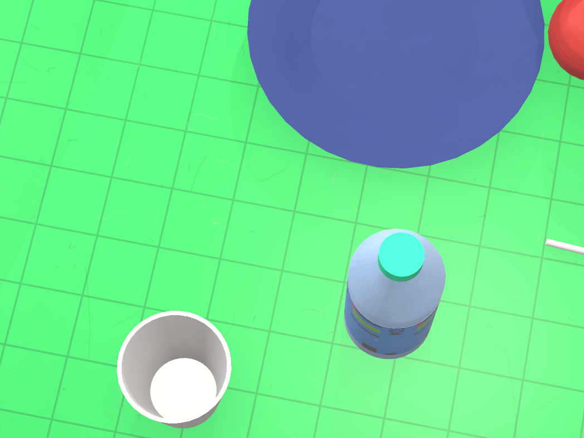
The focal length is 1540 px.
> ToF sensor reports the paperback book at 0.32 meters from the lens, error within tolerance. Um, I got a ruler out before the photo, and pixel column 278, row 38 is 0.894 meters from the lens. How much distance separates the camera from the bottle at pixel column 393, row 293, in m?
0.752 meters
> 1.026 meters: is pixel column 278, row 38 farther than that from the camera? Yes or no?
no
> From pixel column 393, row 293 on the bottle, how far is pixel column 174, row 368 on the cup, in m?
0.153 meters
